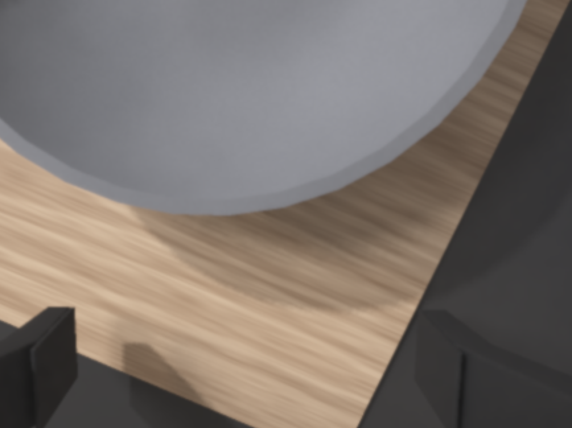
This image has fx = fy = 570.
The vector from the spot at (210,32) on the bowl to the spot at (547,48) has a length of 3 inches.
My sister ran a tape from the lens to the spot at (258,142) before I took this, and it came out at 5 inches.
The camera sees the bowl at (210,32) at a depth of 5 inches.
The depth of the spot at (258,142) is 5 inches.
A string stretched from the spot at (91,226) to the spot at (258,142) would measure 2 inches.
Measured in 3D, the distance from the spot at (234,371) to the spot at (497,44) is 4 inches.
